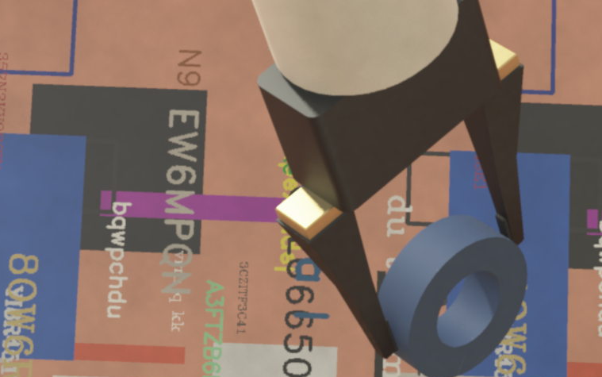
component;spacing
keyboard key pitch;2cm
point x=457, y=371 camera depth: 89cm.
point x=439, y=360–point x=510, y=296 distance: 4cm.
